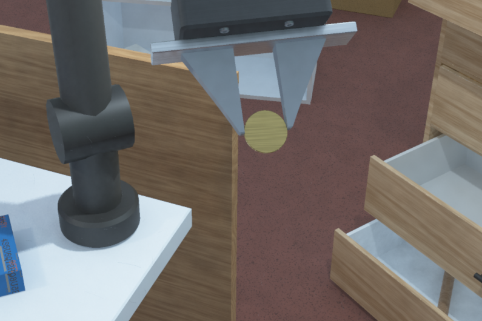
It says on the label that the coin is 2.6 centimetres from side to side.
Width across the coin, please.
2.6 centimetres
